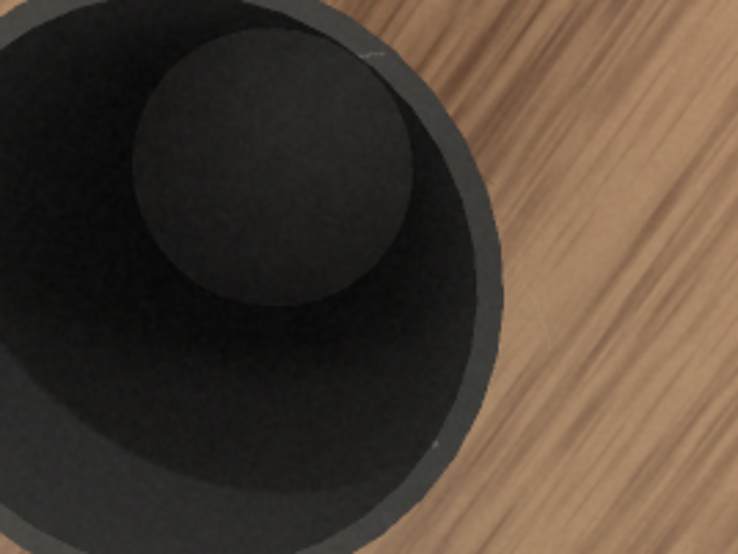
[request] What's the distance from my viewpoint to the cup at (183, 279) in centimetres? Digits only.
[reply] 27.1
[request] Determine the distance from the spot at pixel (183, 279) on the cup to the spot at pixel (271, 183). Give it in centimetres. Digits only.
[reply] 2.1
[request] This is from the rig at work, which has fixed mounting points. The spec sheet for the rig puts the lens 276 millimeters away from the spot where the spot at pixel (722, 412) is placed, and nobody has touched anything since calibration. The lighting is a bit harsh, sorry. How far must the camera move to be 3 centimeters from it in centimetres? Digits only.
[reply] 24.6
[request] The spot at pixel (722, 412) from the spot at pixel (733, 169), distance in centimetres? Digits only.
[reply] 4
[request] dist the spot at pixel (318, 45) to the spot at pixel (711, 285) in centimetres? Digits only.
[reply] 7.5
